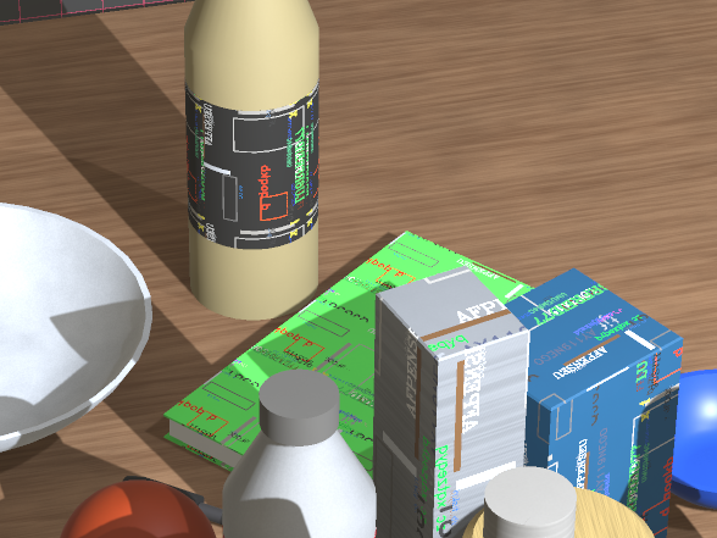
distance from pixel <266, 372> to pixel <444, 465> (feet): 0.8
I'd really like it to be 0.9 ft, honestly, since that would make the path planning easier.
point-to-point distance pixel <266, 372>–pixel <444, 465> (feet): 0.8
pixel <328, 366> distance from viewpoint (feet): 5
